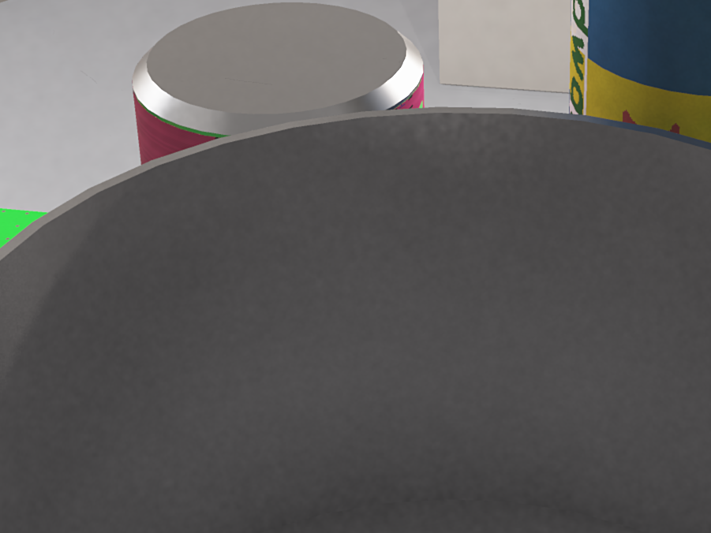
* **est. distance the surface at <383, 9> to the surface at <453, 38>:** 31.3 cm.
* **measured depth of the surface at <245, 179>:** 45 cm.
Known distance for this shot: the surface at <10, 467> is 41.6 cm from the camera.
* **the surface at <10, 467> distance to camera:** 41.6 cm.
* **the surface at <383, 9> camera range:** 306.9 cm.
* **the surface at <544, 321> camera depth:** 47.4 cm.
